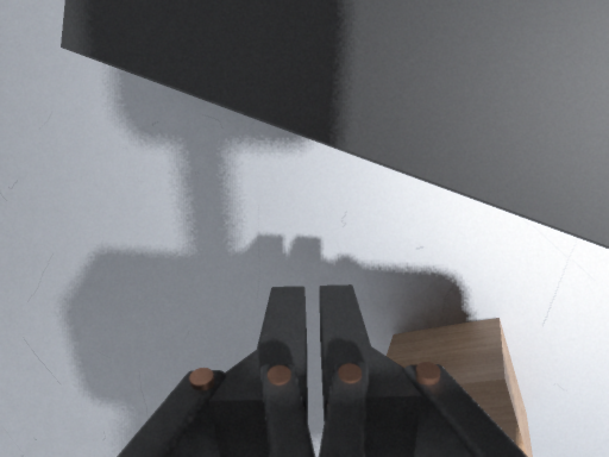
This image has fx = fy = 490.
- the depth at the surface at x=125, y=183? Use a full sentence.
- The distance between the lens and the surface at x=125, y=183 is 19.6 cm.
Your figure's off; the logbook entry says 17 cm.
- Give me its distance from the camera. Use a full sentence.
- Along the camera's viewing axis, the surface at x=125, y=183 is 17 cm out.
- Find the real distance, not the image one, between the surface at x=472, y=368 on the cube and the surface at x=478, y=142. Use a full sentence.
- The Euclidean distance from the surface at x=472, y=368 on the cube to the surface at x=478, y=142 measures 5.7 cm.
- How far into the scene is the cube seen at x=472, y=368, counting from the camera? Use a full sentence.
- Measured from the camera, the cube seen at x=472, y=368 is 12 cm away.
